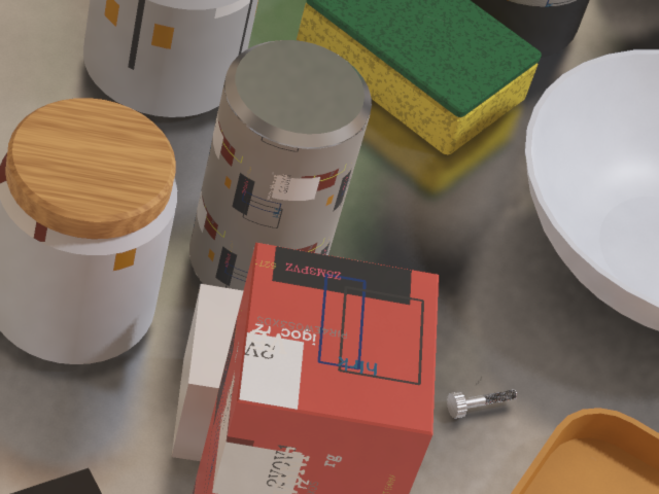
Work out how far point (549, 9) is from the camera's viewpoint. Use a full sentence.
The camera is separated from point (549, 9) by 41.9 in.
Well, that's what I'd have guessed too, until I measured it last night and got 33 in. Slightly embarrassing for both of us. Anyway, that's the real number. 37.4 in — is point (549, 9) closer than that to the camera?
Yes.
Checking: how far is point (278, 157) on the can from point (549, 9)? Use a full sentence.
The straight-line distance between point (278, 157) on the can and point (549, 9) is 8.3 in.
